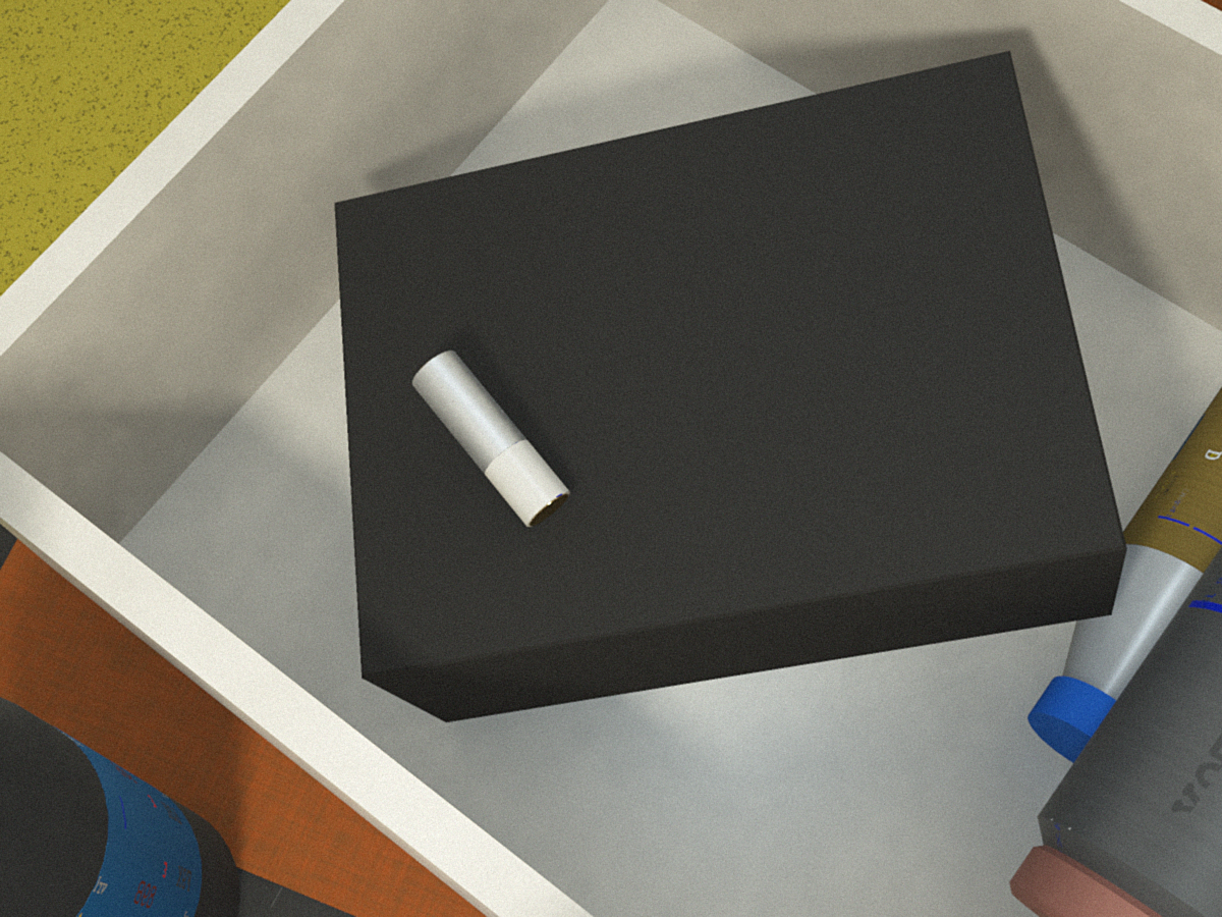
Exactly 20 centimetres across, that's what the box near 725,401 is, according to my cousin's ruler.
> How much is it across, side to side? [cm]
20
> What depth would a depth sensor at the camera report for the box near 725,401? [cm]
43.5
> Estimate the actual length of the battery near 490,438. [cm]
5.2
